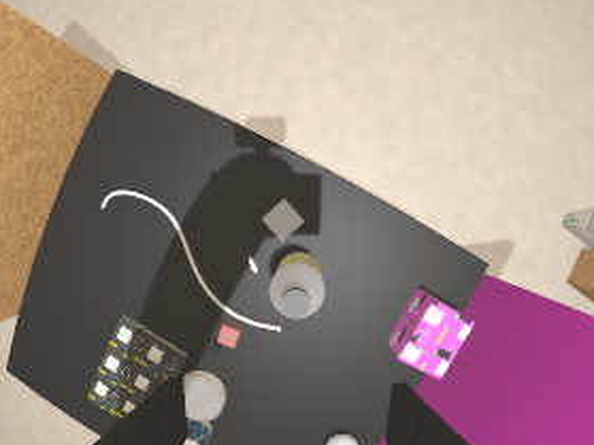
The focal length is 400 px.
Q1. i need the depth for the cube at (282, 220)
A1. 0.574 m

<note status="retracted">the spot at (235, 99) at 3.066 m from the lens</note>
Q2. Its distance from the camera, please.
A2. 1.514 m

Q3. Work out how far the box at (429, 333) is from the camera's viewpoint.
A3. 0.53 m

